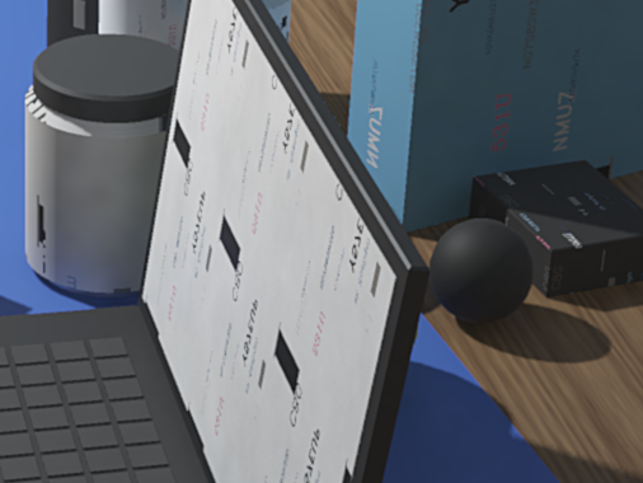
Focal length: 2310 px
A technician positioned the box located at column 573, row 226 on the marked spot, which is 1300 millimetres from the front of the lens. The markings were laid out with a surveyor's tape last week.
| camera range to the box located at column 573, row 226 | 1300 millimetres |
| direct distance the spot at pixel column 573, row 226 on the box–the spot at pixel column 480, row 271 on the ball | 98 millimetres |
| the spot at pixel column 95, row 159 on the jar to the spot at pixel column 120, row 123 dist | 23 millimetres |
